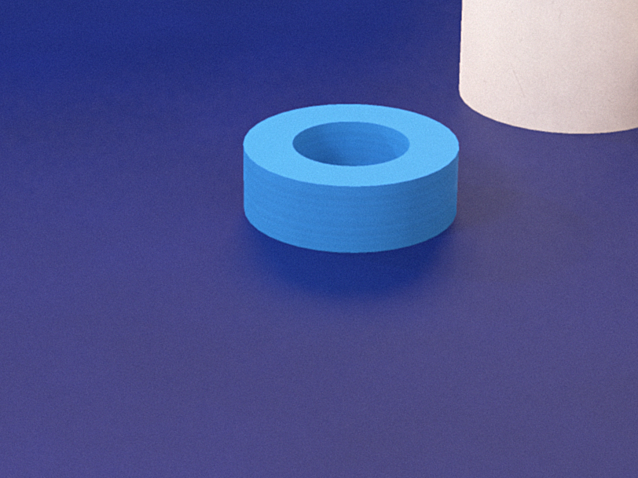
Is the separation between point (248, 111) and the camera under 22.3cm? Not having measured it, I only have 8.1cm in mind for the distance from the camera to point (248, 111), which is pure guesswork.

no

